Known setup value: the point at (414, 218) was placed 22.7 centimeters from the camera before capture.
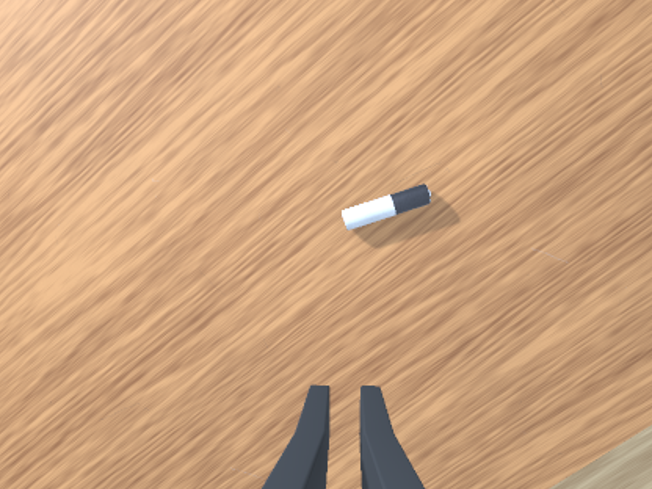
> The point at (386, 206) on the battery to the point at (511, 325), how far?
9.8 centimeters
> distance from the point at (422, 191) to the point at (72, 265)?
18.8 centimeters
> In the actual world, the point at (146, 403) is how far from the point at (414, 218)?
18.5 centimeters
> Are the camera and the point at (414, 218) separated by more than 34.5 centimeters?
nope
